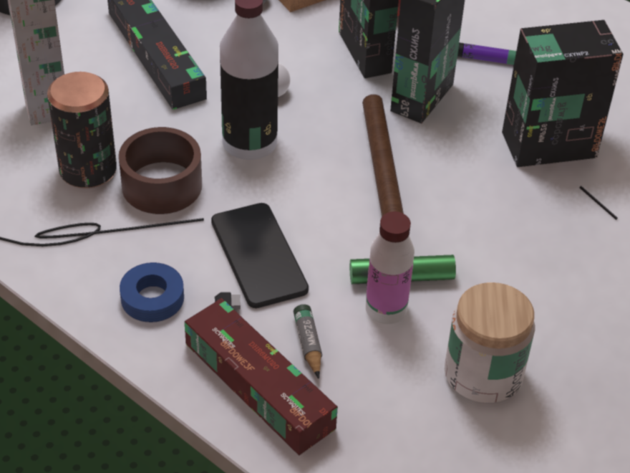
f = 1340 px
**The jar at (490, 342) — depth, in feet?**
4.1ft.

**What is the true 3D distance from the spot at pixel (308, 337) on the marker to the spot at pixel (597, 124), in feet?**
1.4ft.

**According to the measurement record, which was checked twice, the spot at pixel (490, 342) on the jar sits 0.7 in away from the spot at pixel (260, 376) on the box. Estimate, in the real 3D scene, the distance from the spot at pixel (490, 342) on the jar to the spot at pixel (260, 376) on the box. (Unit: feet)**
That 0.7 in doesn't fit this picture. I'd estimate 0.7ft.

